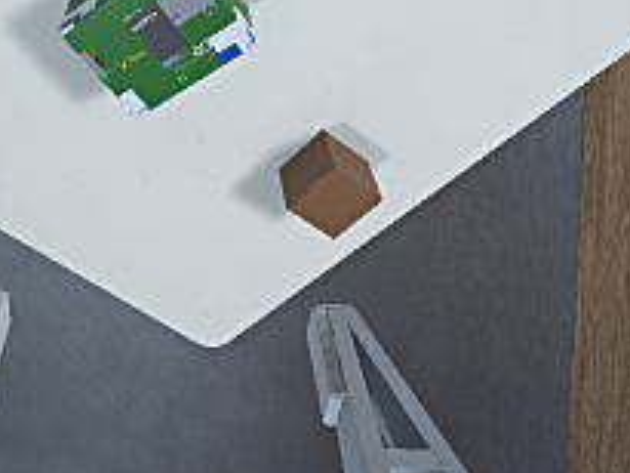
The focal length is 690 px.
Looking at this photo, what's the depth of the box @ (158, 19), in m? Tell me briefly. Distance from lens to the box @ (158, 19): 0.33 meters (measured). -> That's 0.33 meters.
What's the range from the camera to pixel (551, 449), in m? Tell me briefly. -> 0.746 meters from the camera.
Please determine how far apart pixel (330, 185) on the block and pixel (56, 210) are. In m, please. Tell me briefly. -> It comes to 0.194 meters.
